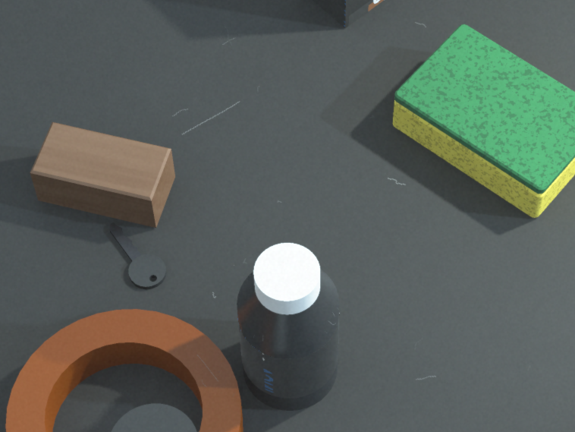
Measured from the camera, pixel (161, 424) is 19.9 inches away.
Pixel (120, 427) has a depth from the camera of 19.9 inches.
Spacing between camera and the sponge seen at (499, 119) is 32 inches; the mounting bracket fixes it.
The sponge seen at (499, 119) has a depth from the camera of 32 inches.
